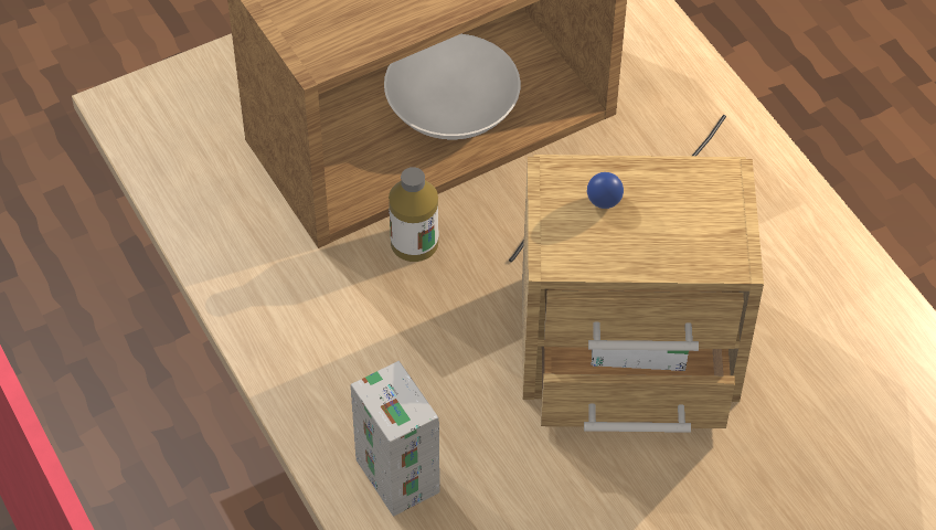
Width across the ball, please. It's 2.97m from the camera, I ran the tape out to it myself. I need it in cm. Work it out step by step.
Distance from the camera ≈ 297.0 cm (your figure)
Endpoints: (587, 190), (623, 190)
Size in the image = 623 - 587 = 36 px
Focal length ≈ 2060 px
Actual size = distance from the camera * size in the image / focal length = 297.0 * 36 / 2060 = 5.2 cm
